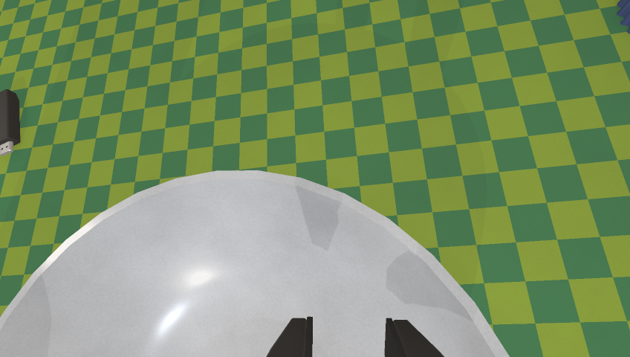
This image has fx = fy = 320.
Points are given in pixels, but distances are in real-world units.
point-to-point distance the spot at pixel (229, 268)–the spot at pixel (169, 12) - 179mm
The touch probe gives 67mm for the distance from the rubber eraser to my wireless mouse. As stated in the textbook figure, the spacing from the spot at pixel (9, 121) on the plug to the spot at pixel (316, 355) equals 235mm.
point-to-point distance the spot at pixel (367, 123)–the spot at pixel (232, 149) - 73mm
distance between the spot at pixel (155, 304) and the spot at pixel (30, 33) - 236mm
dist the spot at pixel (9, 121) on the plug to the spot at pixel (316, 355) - 235mm
